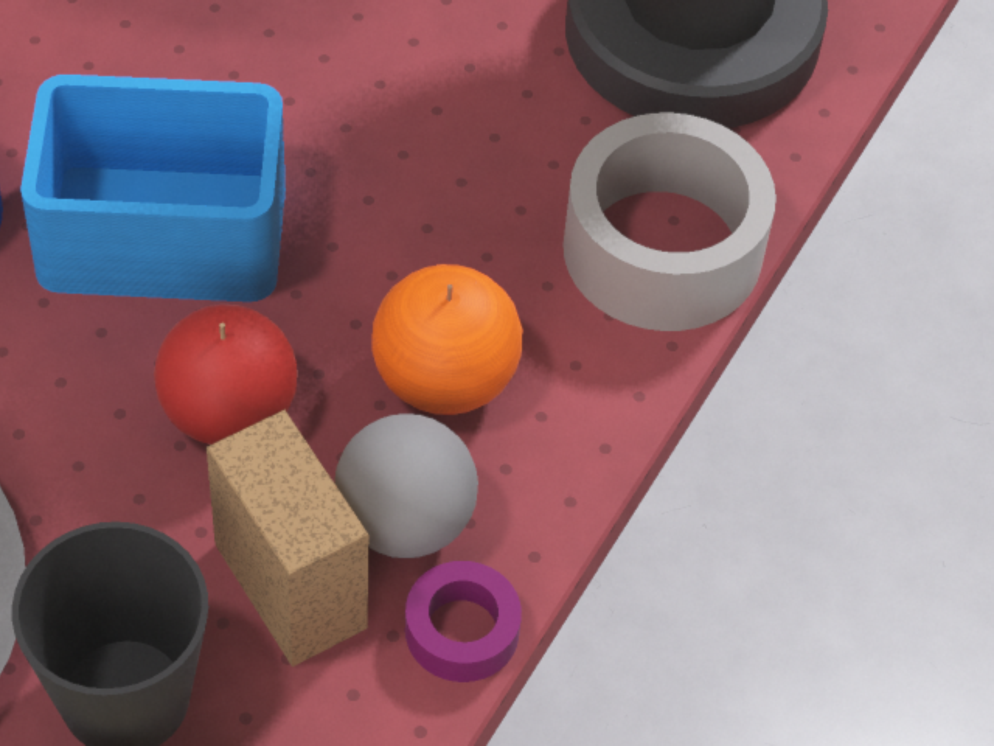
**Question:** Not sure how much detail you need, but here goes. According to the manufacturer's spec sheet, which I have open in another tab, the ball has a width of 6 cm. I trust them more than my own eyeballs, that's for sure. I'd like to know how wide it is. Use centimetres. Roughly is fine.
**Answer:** 6 cm

